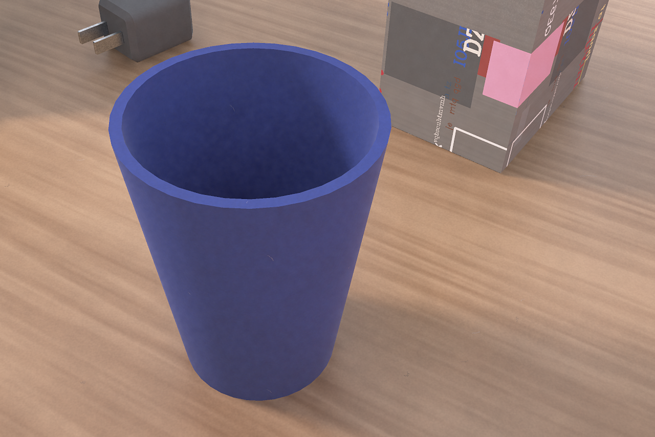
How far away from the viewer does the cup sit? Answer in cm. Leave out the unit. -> 17
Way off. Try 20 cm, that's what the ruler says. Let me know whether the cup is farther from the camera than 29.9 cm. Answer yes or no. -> No.
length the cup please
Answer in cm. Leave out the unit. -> 11.4
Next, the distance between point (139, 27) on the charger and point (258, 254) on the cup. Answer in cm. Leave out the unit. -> 25.2
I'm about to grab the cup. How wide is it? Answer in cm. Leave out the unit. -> 7.2
